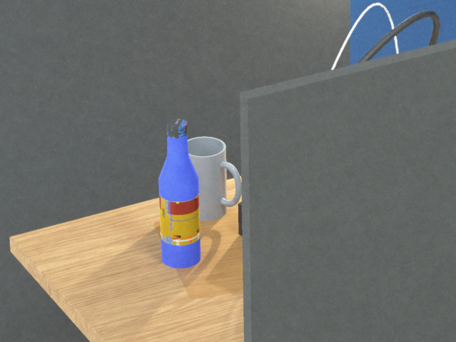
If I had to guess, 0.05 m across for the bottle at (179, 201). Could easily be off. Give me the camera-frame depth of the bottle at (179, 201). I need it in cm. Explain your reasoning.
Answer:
Real size ≈ 5.9 cm
Opposite edges: (159, 194), (198, 193)
Size in pixels = √((198 − 159)² + (194 − 193)²) = 39 px
Focal length ≈ 2320 px
Distance from the camera = focal length × real size / size in pixels = 2320 × 5.9 / 39 = 351.0 cm
